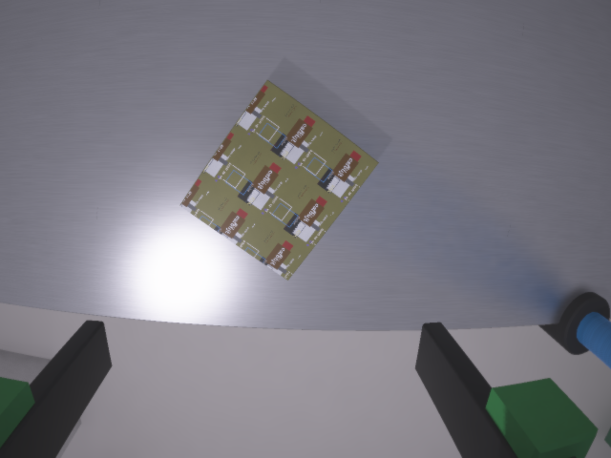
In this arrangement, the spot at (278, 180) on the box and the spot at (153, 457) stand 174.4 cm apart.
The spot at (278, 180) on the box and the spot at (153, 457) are 174.4 cm apart.
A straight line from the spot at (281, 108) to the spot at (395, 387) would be 143.7 cm long.
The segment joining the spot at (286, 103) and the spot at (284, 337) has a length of 119.2 cm.
